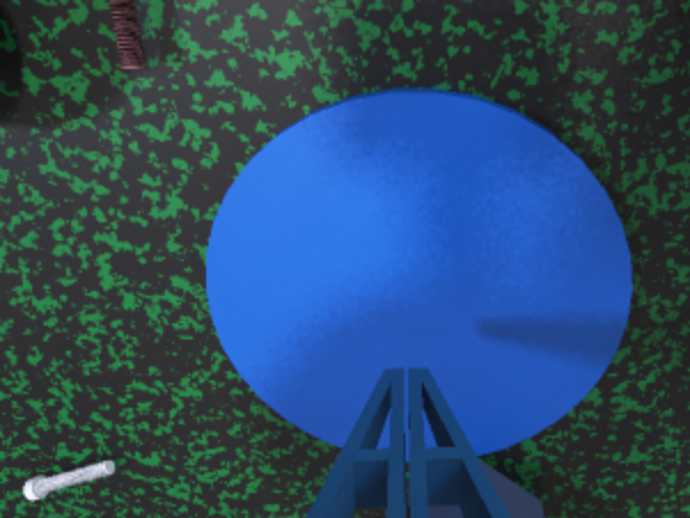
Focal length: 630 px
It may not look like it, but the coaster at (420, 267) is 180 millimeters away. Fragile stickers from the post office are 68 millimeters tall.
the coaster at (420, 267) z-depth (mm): 180
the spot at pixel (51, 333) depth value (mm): 217
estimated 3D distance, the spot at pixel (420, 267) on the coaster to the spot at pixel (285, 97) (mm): 60
